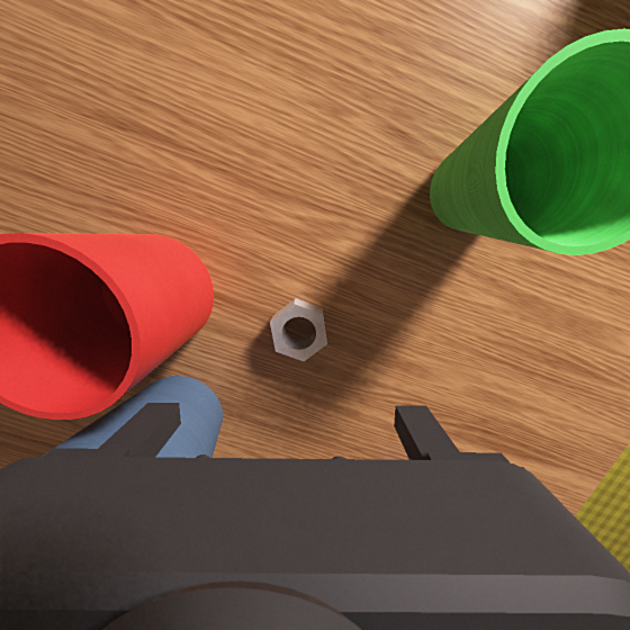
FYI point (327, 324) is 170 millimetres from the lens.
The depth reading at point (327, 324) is 170 millimetres.
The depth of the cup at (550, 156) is 123 millimetres.
